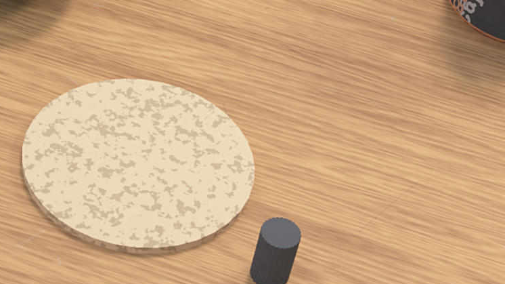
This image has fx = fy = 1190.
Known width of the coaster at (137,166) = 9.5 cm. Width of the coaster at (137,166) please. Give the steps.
Physical size: about 9.5 cm (from the question)
There's nothing to calculate: the width is 9.5 cm.
